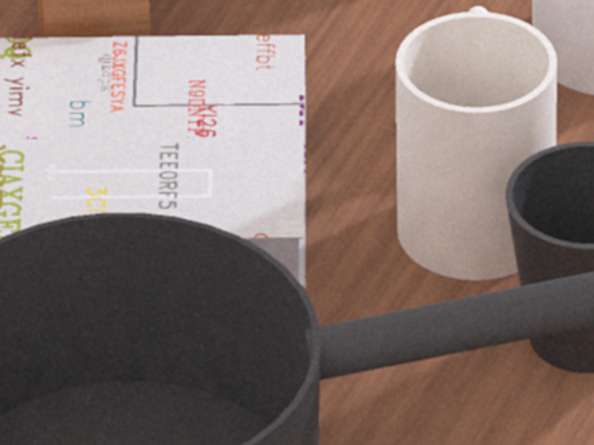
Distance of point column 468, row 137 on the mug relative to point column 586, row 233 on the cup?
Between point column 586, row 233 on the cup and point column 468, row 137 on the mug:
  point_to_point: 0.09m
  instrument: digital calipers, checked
It comes to 0.09m.
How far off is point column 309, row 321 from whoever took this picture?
That's 3.06m.
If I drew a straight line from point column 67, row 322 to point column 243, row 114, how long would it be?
Straight line: 0.22m.
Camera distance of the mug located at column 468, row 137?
3.2m from the camera.
